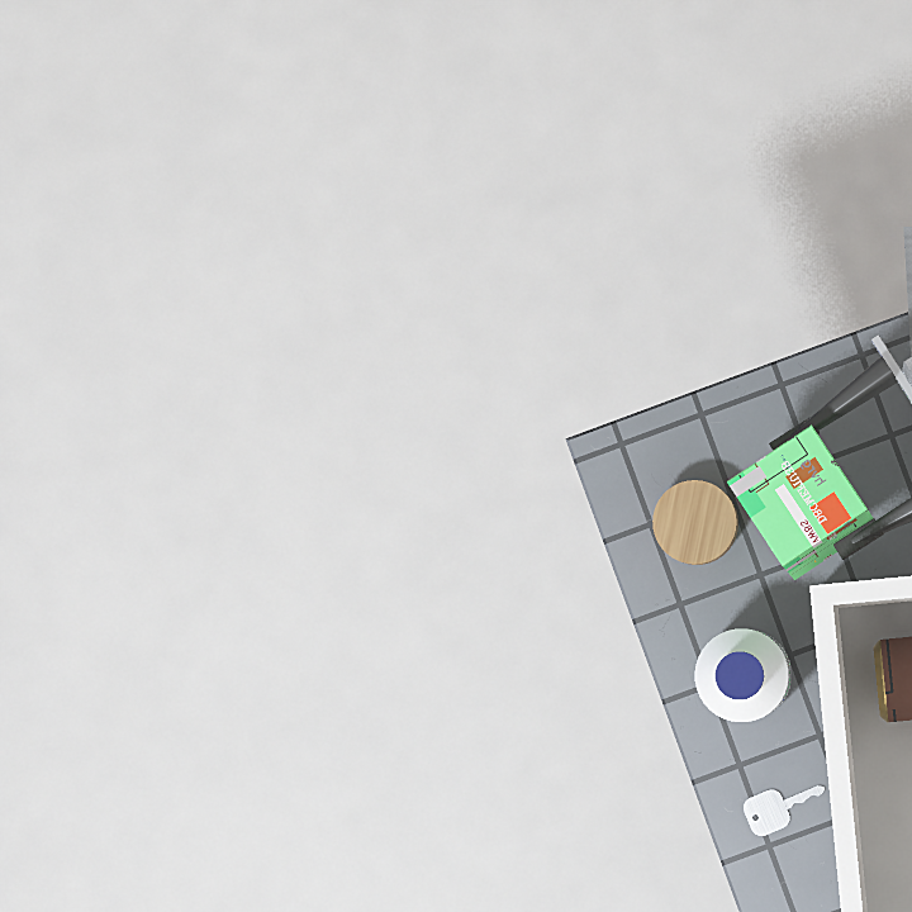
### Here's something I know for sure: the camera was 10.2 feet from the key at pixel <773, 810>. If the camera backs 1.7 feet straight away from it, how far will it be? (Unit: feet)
11.9 feet

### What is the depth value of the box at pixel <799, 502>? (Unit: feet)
9.7 feet

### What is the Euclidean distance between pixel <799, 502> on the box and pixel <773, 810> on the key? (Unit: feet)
0.8 feet

